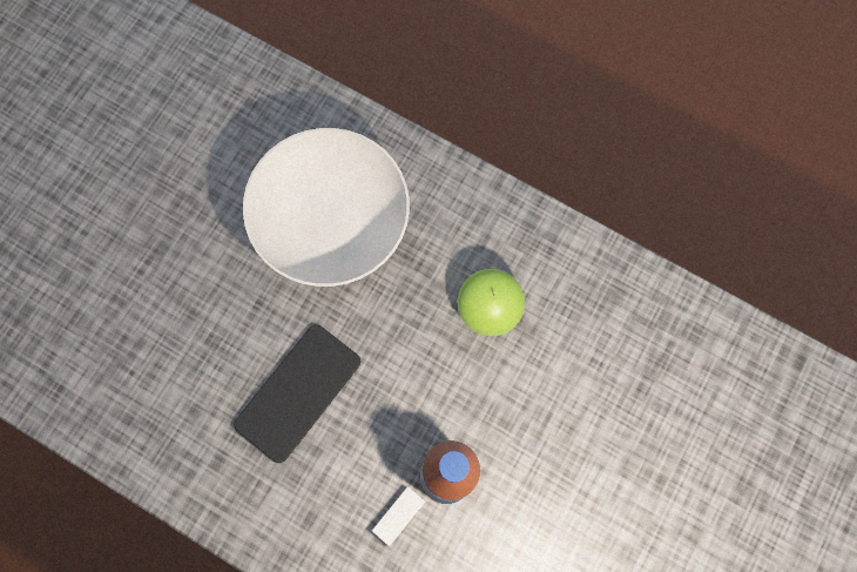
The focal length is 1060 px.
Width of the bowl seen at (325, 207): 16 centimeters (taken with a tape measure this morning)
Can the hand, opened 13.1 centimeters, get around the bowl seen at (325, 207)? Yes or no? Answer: no
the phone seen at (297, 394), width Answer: approx. 6 centimeters
